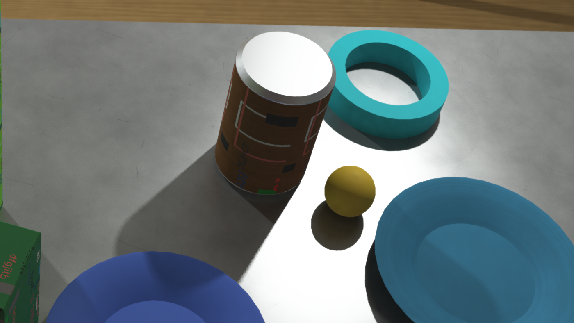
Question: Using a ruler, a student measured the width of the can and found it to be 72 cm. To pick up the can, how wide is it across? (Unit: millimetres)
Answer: That 72 cm doesn't fit this picture. I'd estimate 72 millimetres.

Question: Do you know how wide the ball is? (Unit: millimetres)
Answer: 39 millimetres

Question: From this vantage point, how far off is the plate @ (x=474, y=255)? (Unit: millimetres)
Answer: 793 millimetres

